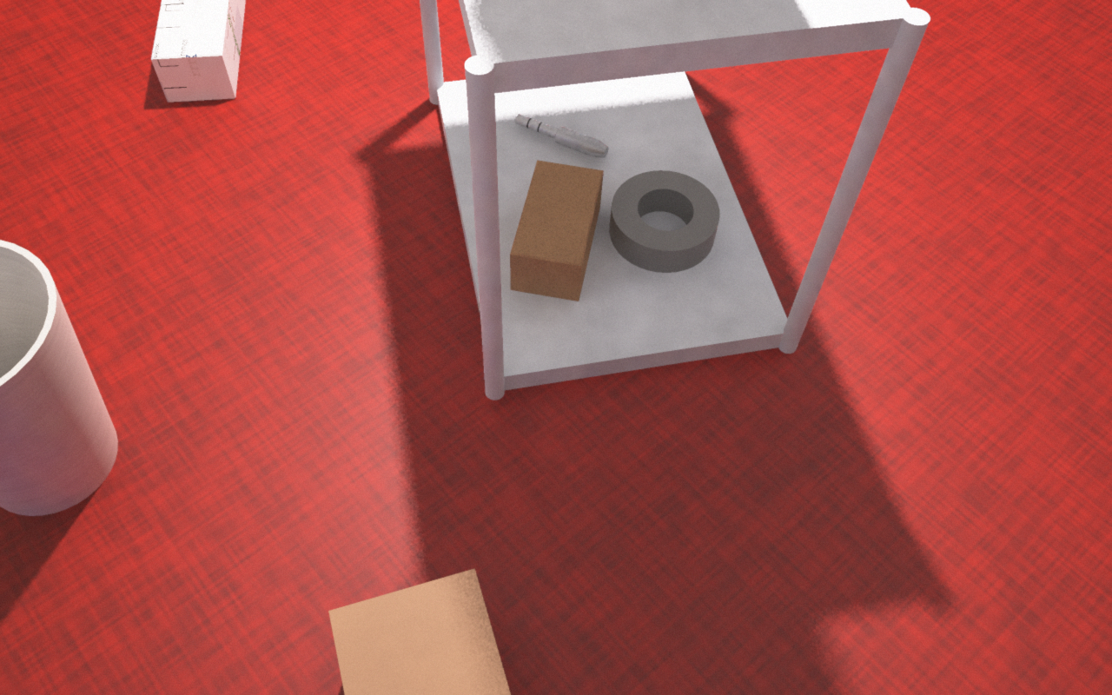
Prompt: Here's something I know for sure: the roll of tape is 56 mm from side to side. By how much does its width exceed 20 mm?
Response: 36 mm

